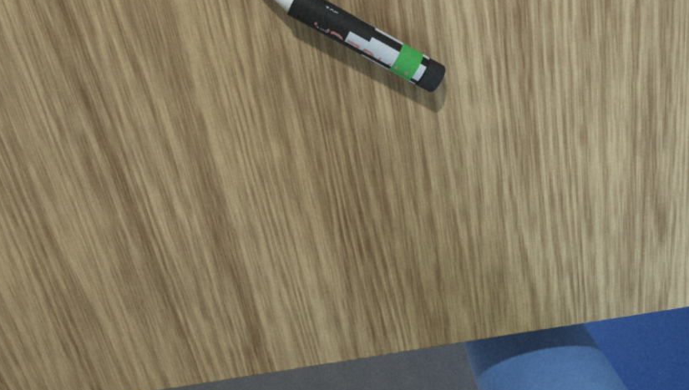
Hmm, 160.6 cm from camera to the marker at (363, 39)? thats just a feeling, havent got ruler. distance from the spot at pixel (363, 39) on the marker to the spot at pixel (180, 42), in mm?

88

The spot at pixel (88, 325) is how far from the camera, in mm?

343

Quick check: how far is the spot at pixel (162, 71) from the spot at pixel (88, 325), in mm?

157

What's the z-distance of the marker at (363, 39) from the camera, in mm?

271

